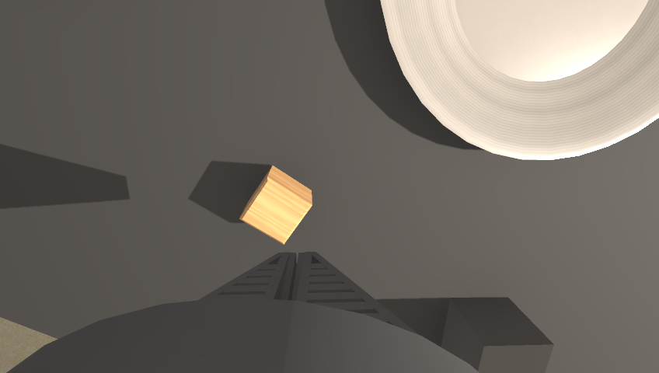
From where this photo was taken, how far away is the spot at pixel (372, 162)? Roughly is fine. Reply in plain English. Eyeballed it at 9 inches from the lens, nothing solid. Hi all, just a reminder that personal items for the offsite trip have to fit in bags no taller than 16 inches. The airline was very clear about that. It's 7 inches away.
